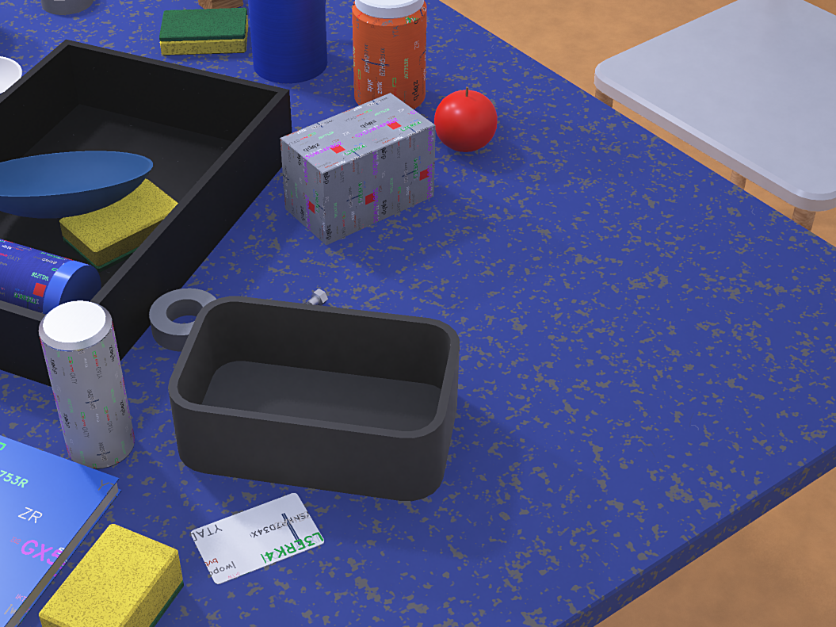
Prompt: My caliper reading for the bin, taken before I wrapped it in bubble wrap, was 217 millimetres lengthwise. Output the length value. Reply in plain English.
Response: It's 217 millimetres long.

